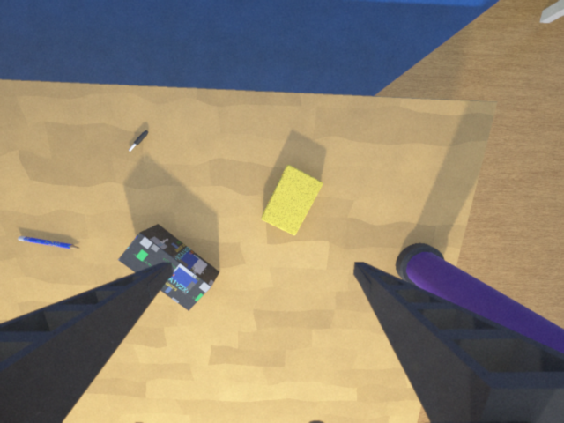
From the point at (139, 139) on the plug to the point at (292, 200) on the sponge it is 29.3cm.
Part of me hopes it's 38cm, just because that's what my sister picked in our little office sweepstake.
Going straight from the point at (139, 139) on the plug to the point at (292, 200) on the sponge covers 29.3cm.
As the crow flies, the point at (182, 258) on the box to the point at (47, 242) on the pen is 28.4cm.
